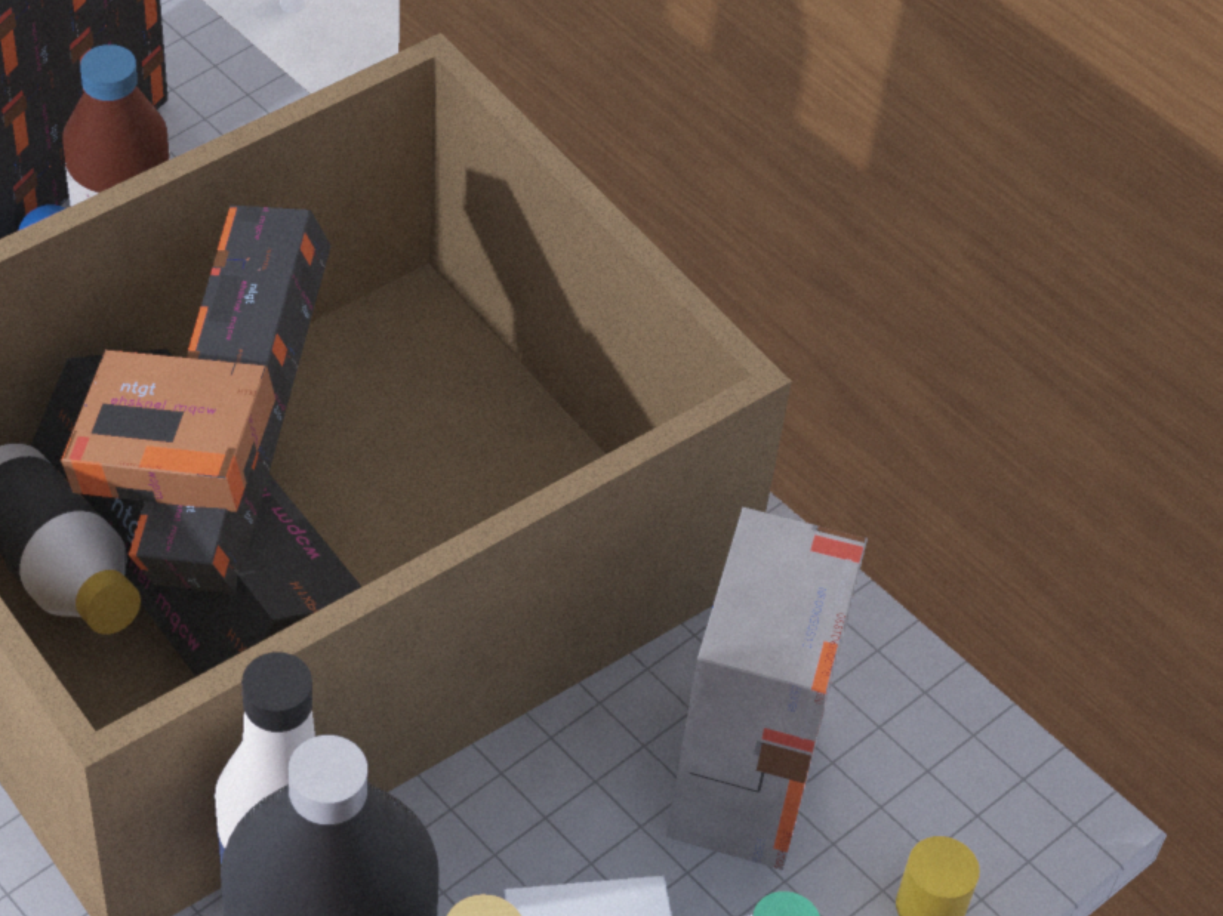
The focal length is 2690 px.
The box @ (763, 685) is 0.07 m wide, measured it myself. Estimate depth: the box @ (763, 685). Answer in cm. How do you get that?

Physical size ≈ 7.0 cm, as given
Edges: (694, 671), (825, 704)
Size in pixels = √((825 − 694)² + (704 − 671)²) = 135 px
Depth = focal length × physical size ÷ size in pixels = 2690 × 7.0 ÷ 135 = 139.5 cm
